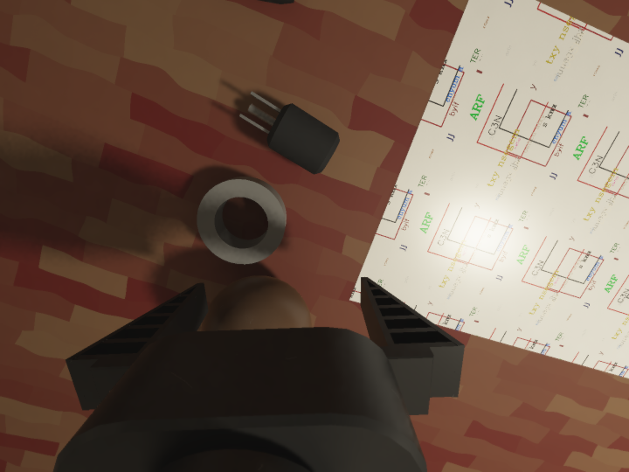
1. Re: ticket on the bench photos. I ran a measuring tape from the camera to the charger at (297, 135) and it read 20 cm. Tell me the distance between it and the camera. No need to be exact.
20 cm from the camera.
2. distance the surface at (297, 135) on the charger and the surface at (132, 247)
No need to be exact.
It comes to 17 cm.
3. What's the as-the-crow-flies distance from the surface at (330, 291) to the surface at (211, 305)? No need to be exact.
Straight line: 11 cm.
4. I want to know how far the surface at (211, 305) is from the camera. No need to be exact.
The camera is 22 cm from the surface at (211, 305).
